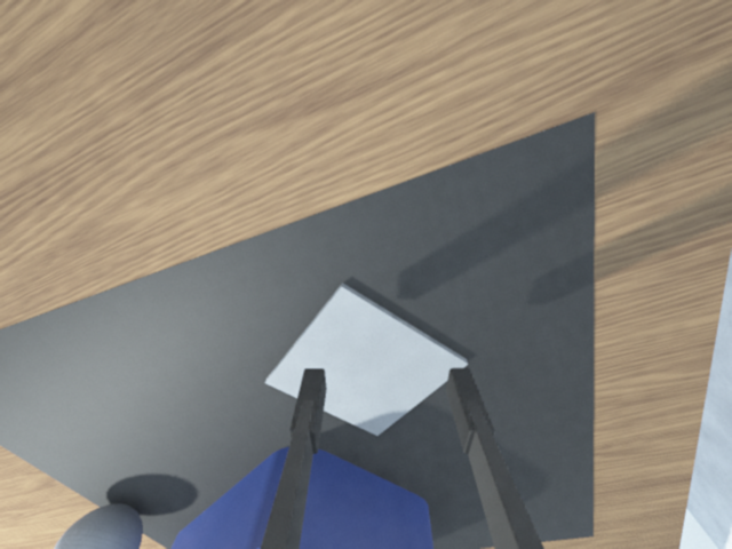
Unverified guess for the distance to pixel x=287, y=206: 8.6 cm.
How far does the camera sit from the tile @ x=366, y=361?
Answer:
18.5 cm
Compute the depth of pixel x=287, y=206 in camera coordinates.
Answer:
14.3 cm
